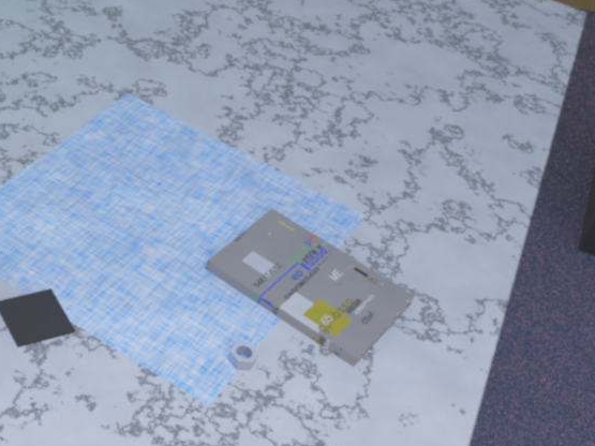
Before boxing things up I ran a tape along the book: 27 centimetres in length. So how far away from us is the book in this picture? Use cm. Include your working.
Actual size = 27.0 cm (as stated)
Edges: (239, 236), (384, 331)
Apparent size = √((384 - 239)² + (331 - 236)²) = 173 px
Focal length ≈ 1060 px
Distance = focal length × actual size / apparent size = 1060 × 27.0 / 173 = 165.4 cm
